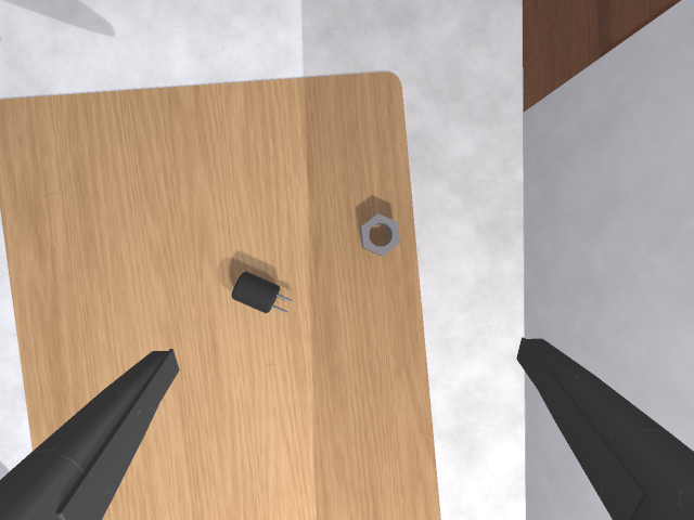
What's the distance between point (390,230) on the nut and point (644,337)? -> The distance is about 416mm.
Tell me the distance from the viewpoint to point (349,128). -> I'd say 362mm.
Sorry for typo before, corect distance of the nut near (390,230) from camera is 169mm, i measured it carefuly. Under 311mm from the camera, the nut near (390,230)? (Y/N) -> Y
